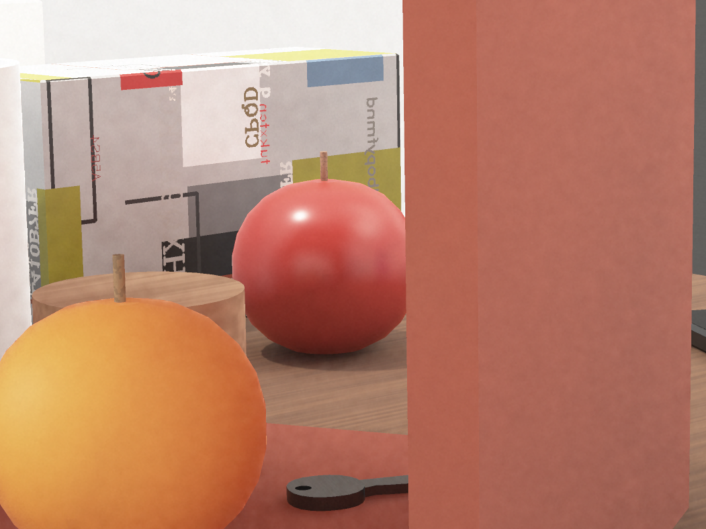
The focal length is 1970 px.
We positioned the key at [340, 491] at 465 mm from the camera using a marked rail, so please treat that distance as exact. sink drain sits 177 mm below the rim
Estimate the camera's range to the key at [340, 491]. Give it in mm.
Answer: 465
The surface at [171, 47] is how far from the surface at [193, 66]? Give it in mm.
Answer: 3003
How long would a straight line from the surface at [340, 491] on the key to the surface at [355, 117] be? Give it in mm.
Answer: 329
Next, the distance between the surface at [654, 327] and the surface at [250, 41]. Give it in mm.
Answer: 3442
